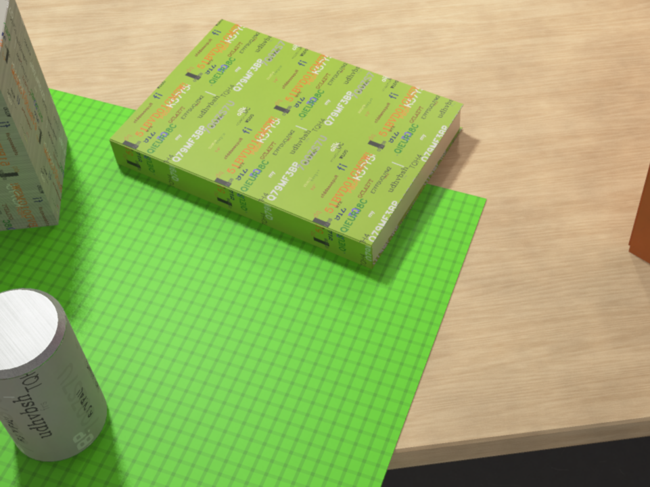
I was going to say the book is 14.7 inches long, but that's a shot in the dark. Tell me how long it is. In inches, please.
about 9.9 inches
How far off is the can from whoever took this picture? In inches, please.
about 25.2 inches
